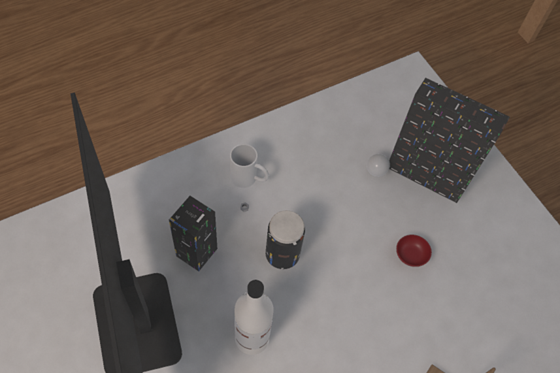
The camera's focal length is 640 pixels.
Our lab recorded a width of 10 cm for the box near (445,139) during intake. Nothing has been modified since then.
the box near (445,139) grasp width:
10 cm.
